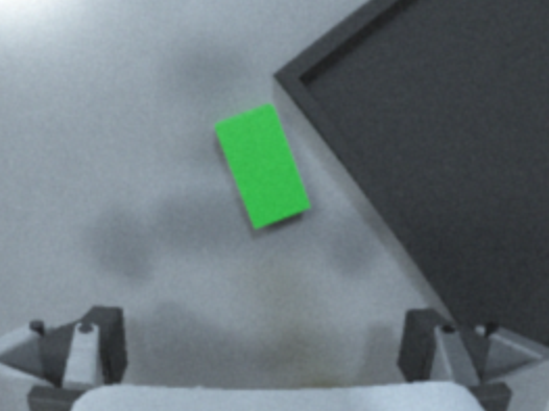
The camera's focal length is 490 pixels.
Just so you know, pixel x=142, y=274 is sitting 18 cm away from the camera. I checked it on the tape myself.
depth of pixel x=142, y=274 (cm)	18
